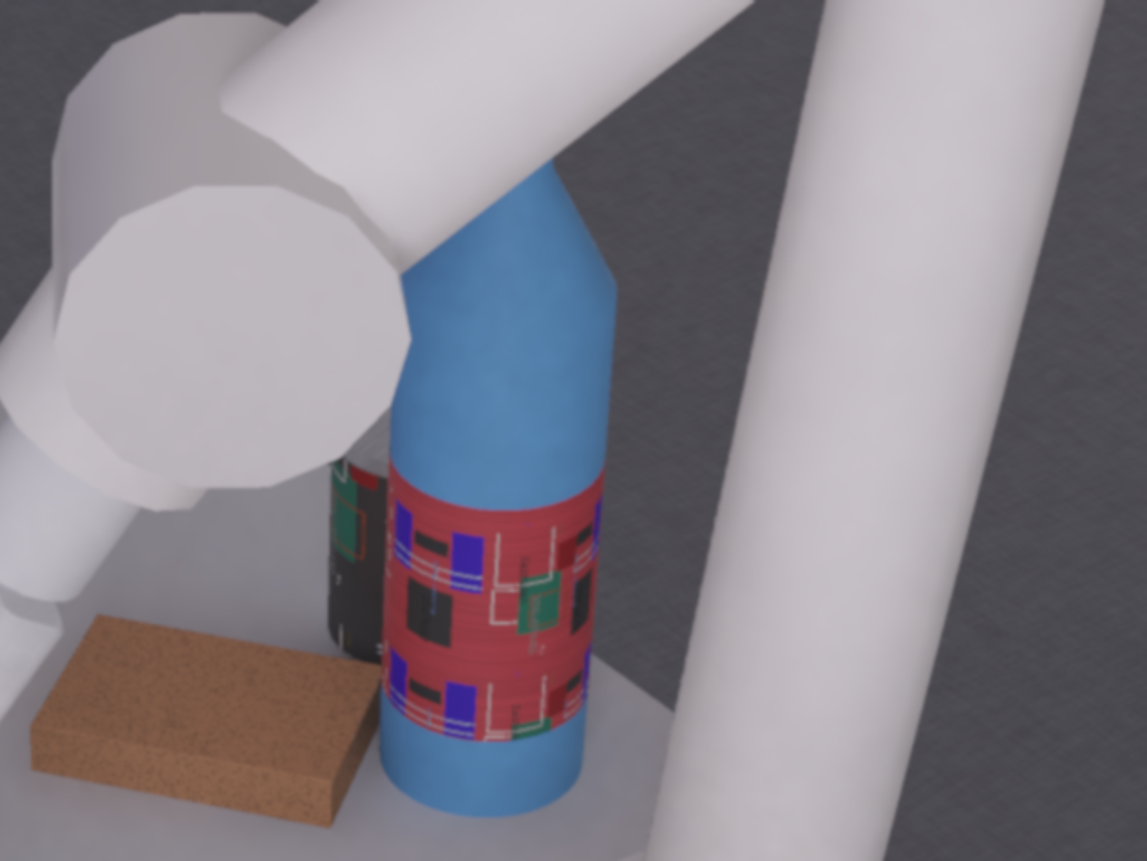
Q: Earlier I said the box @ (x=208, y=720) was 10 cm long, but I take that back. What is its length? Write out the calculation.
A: Distance ≈ 156.4 cm
Edges: (51, 690), (366, 749)
Span in pixels = √((366 − 51)² + (749 − 690)²) = 320 px
Focal length ≈ 3660 px
Real span = distance × span in pixels ÷ focal length = 156.4 × 320 ÷ 3660 = 13.7 cm
